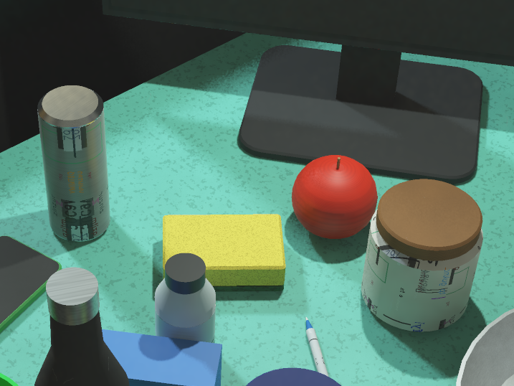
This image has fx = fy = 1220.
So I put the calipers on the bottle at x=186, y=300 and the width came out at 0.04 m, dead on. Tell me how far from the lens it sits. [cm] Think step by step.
Actual size ≈ 4.0 cm (your figure)
Edges: (155, 297), (215, 297)
Apparent size = 215 - 155 = 60 px
Distance from the camera = focal length × actual size / apparent size = 1220 × 4.0 / 60 = 81.3 cm
